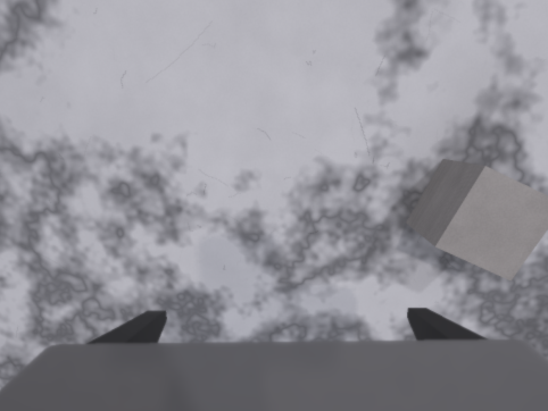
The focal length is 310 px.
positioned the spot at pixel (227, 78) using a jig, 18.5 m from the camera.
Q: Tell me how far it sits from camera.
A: That 18.5 m doesn't fit this picture. I'd estimate 18.5 centimetres.
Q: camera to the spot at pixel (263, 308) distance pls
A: 21.6 centimetres.
